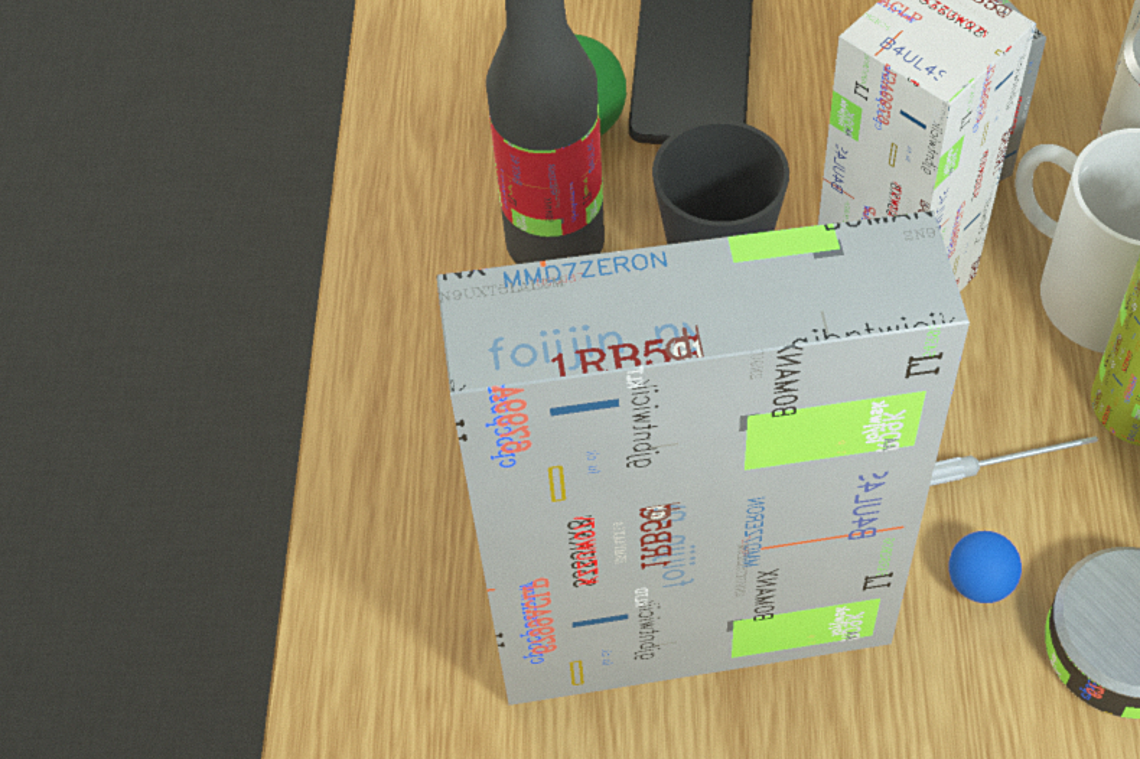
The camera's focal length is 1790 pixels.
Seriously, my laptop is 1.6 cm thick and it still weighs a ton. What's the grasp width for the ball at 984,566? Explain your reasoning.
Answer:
Distance from the camera ≈ 92.9 cm
Edges: (948, 567), (1020, 567)
Size in pixels = 1020 - 948 = 72 px
Real size = distance from the camera · size in pixels / focal length = 92.9 · 72 / 1790 = 3.7 cm
